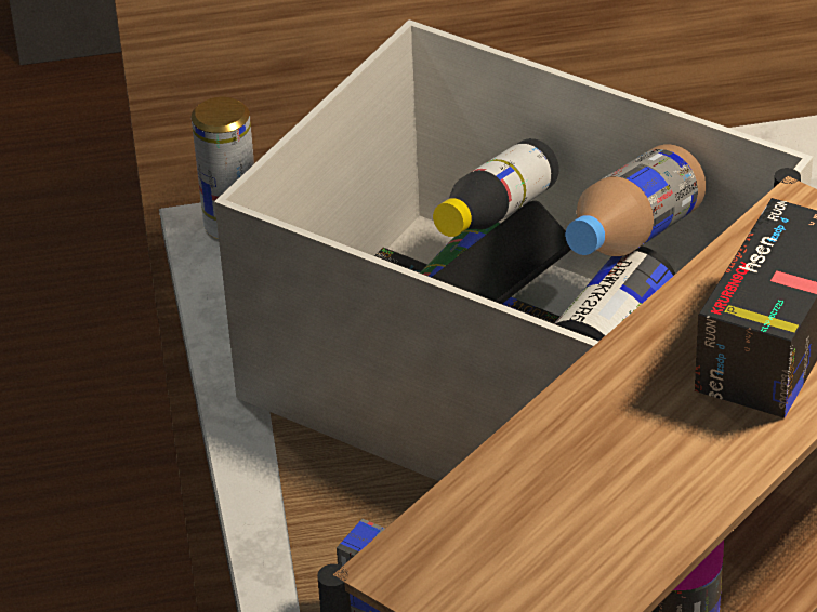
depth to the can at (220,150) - 2.41 metres
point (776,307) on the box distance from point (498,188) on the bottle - 0.57 metres
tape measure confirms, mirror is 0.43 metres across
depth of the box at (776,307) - 1.74 metres
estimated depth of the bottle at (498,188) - 2.26 metres
